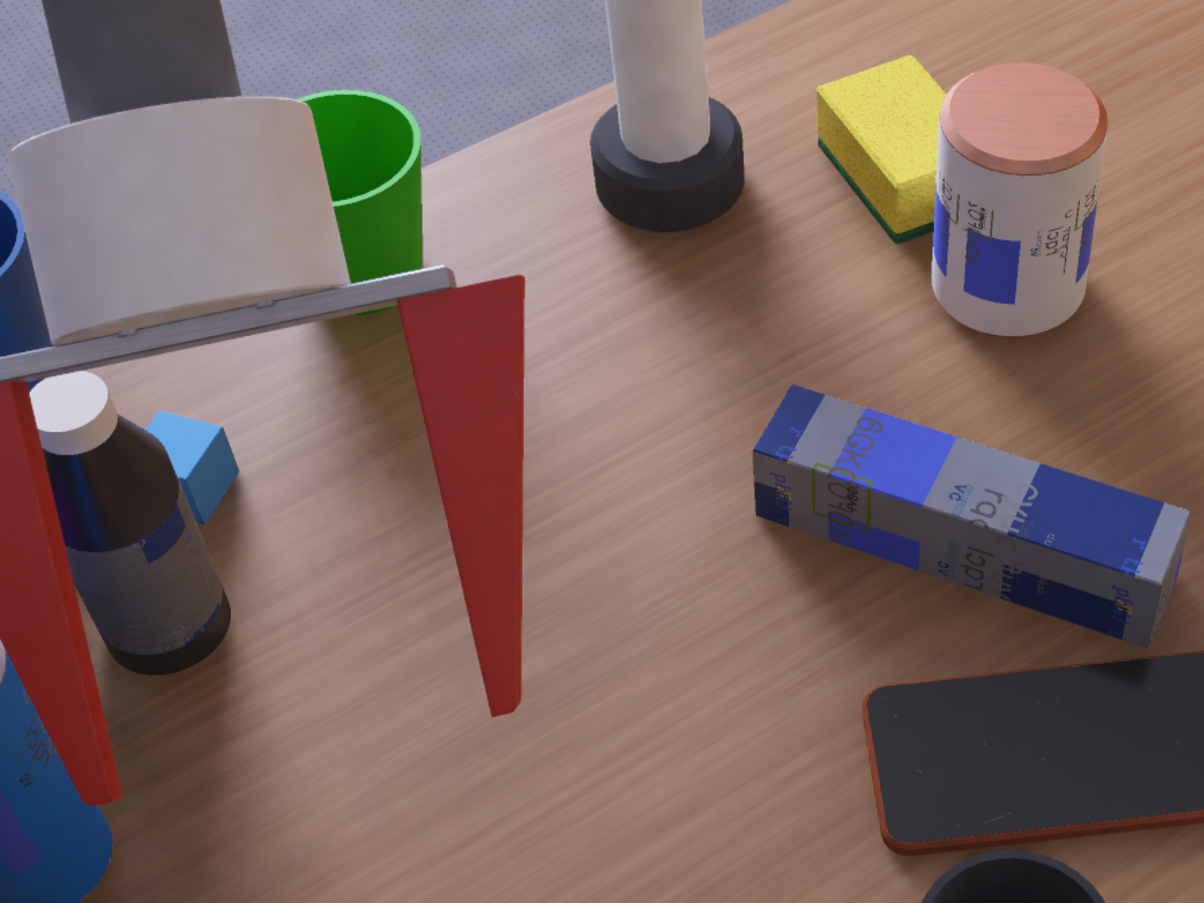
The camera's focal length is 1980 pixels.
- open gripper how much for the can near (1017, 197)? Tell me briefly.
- Somewhere near 7.2 cm.
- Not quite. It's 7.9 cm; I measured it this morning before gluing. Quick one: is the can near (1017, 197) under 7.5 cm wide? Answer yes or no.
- no
